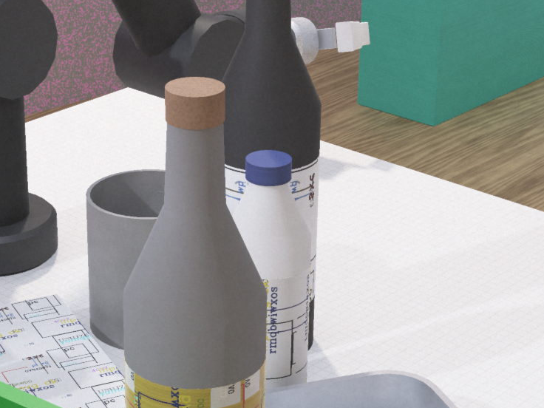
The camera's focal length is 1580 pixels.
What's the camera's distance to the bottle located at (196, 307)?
around 798 millimetres

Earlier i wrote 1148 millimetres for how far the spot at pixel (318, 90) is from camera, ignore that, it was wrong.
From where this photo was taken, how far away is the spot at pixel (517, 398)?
around 1106 millimetres

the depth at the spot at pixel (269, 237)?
around 1019 millimetres

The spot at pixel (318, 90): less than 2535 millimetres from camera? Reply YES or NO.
NO

